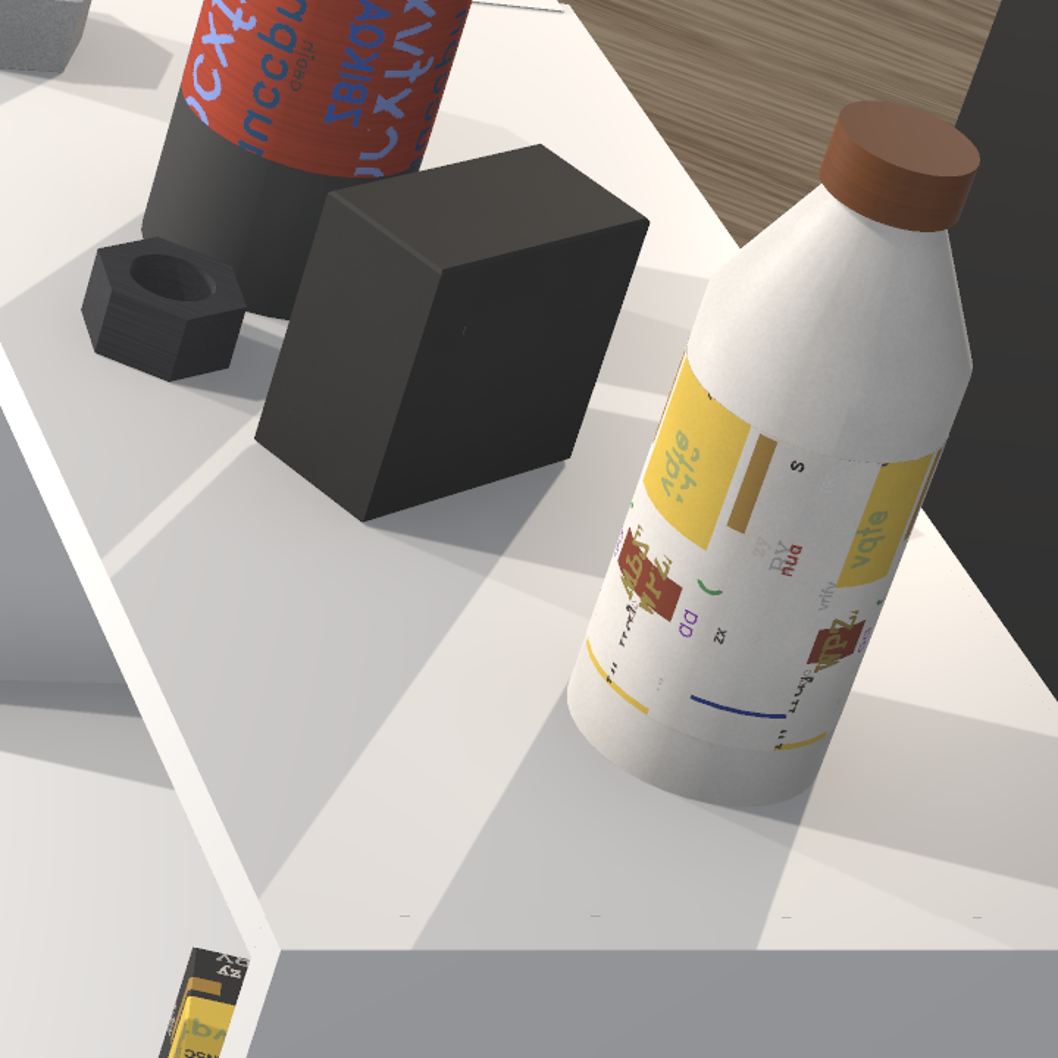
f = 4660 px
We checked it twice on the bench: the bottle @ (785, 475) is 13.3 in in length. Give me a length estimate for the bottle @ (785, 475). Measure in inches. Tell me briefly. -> You said it's 13.3 in.
